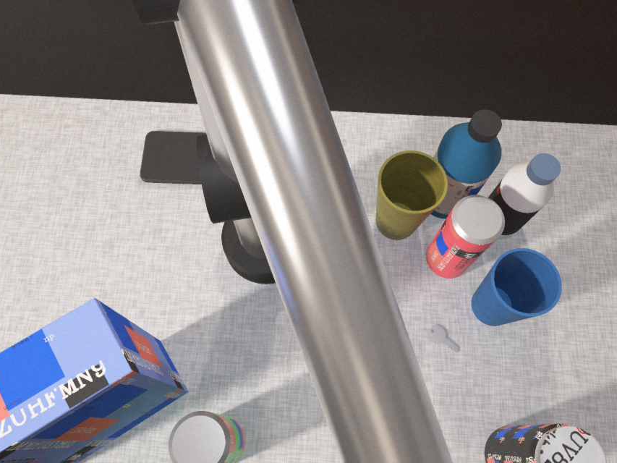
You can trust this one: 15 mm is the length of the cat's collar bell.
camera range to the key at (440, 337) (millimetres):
635
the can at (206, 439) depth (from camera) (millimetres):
474
